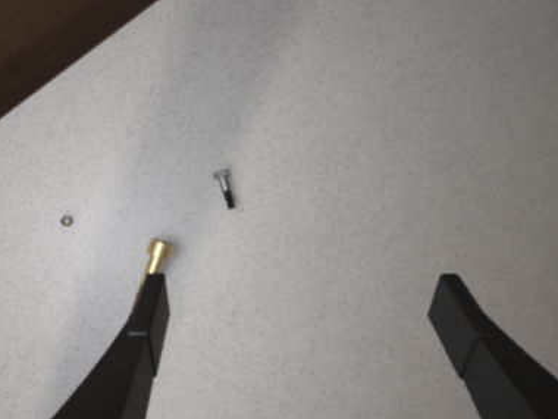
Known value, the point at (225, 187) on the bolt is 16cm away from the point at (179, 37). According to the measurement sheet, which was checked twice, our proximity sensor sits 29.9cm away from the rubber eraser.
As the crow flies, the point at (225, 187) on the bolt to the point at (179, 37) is 16cm.
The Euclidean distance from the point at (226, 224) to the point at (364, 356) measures 19.6cm.
